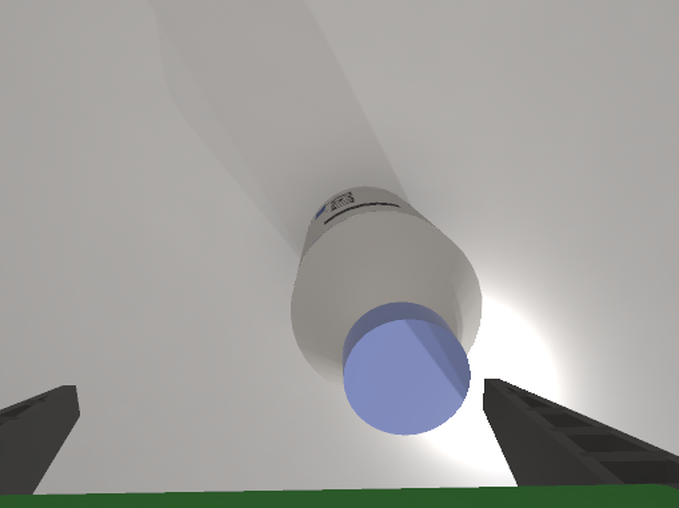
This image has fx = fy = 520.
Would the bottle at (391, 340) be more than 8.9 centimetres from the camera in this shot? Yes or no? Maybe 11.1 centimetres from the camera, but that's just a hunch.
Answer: Yes
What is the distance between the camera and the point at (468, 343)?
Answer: The point at (468, 343) sits about 16.3 centimetres away.
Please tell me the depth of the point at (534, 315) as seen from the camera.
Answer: Roughly 28.6 centimetres.
